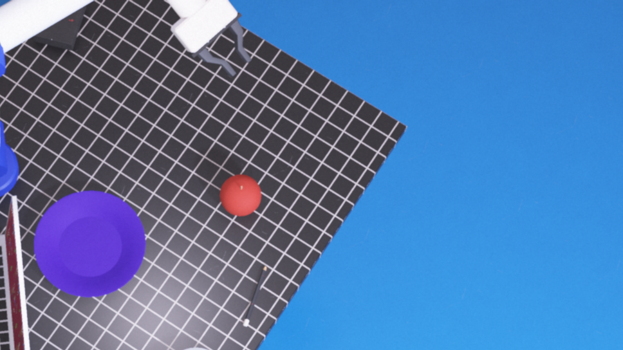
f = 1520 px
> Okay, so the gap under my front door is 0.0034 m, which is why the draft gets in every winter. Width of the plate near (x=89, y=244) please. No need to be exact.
0.2 m
